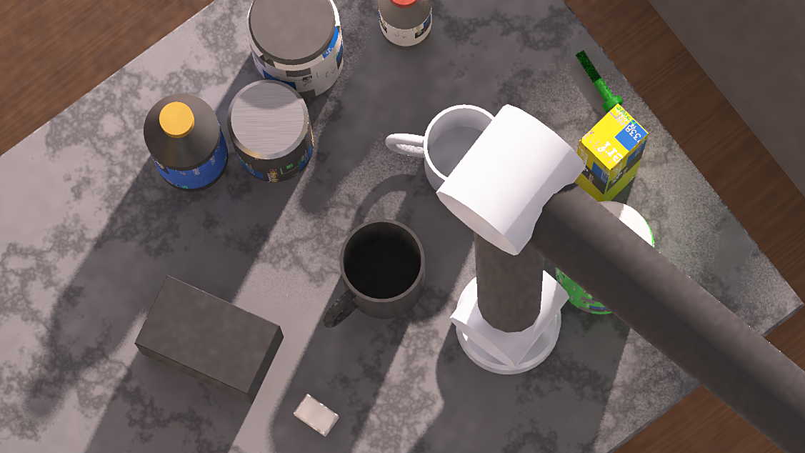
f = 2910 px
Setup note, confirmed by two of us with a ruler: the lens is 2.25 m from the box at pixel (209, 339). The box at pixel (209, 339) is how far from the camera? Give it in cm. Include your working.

Distance from the camera ≈ 225.0 cm (your figure)
There's nothing to calculate: the depth is 225.0 cm.
